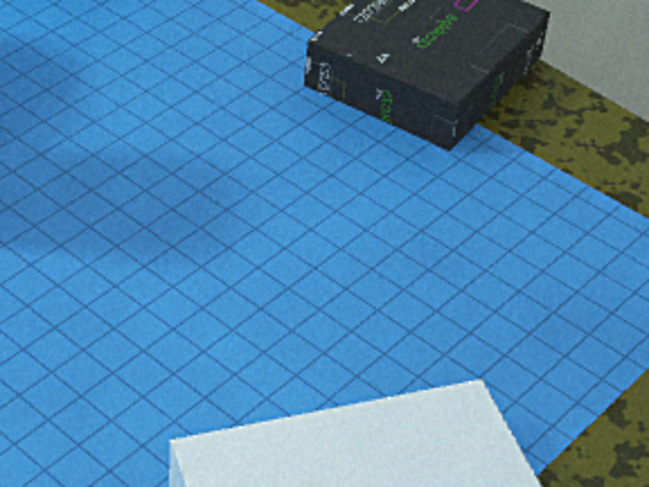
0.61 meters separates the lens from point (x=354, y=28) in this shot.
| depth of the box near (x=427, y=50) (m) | 0.6 |
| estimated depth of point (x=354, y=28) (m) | 0.61 |
